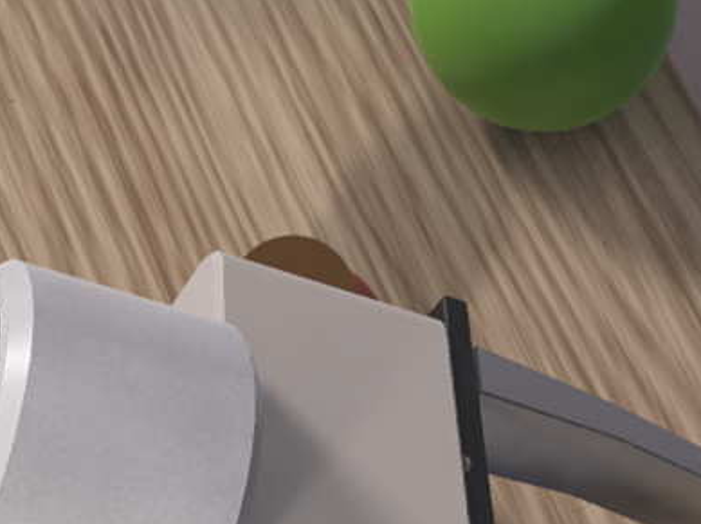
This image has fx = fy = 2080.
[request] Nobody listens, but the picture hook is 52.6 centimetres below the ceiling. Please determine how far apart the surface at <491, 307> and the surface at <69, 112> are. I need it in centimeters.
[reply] 14.6 cm
